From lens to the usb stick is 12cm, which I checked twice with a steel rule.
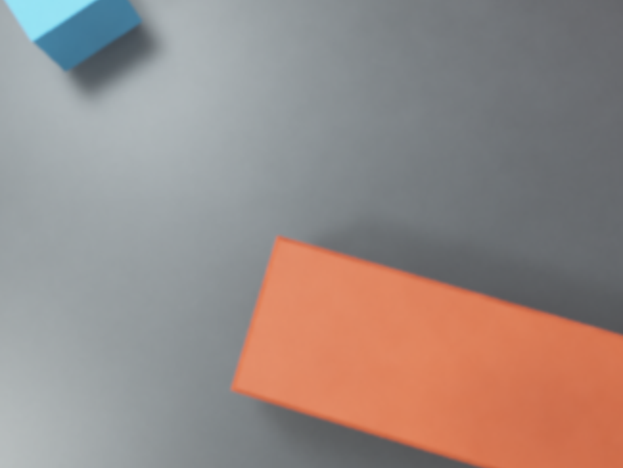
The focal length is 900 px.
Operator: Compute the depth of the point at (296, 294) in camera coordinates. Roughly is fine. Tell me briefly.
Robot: Somewhere near 26cm.
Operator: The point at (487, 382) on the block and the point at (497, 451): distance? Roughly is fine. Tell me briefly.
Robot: Estimated: 2cm.
